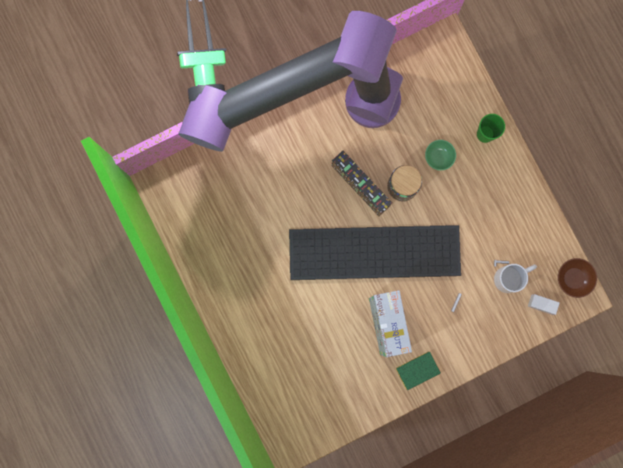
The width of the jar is 8 cm.
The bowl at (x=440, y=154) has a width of 8 cm.
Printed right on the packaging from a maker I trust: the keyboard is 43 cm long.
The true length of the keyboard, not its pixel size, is 43 cm.
